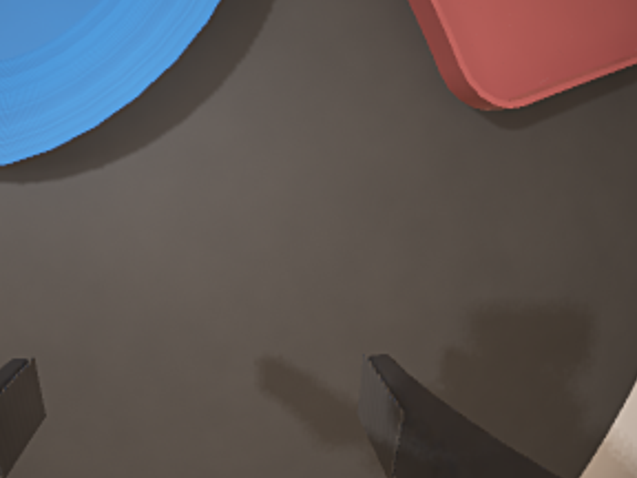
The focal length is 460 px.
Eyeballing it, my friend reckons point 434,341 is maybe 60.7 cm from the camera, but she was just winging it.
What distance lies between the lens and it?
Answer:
23.2 cm.
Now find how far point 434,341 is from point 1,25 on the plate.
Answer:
26.2 cm.
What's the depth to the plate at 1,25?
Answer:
15.7 cm.
